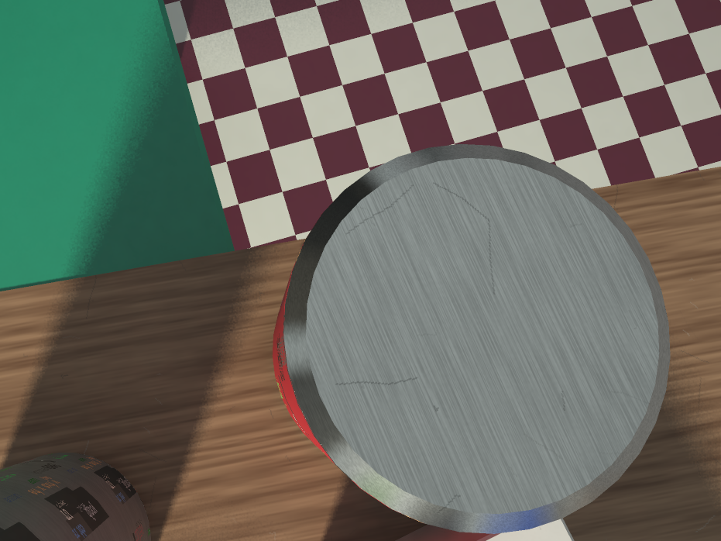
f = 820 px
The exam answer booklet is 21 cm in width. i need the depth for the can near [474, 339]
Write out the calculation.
Real size ≈ 7.3 cm
Endpoints: (333, 201), (620, 475)
Size in the image = √((620 - 333)² + (475 - 201)²) = 397 px
Depth = focal length × real size / size in the image = 820 × 7.3 / 397 = 15.1 cm
